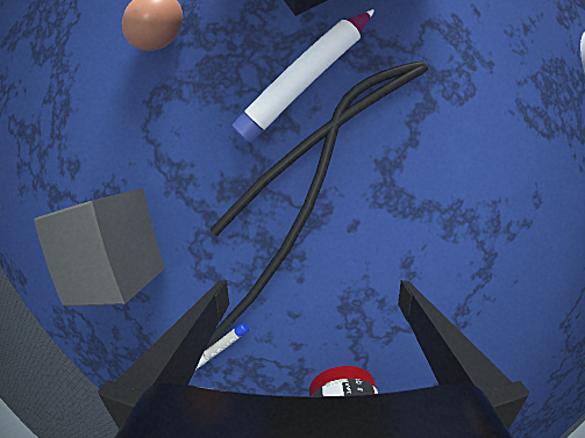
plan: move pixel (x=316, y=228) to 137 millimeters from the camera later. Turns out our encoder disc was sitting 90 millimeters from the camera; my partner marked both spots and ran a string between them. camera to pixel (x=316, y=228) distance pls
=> 180 millimeters
